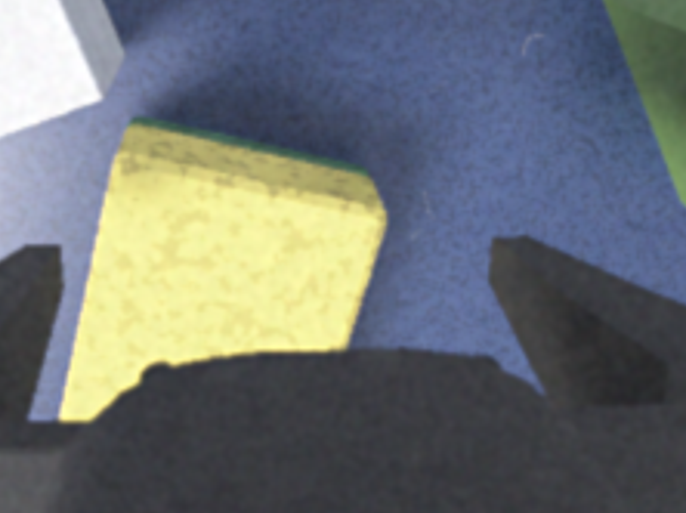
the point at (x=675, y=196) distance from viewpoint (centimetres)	22.4
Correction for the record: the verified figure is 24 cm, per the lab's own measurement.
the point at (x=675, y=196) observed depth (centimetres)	24
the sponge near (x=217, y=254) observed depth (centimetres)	19.8
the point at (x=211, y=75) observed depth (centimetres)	21
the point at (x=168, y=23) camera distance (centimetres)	20.3
